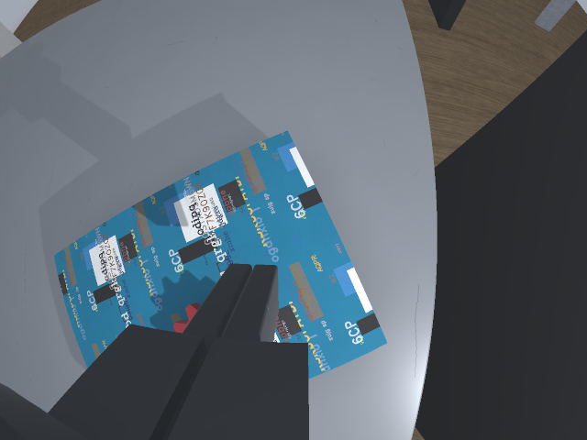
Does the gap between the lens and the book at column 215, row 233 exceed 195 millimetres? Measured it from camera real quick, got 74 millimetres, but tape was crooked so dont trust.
No

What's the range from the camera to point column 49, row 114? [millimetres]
204 millimetres

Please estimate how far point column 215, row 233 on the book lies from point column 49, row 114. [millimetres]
280 millimetres

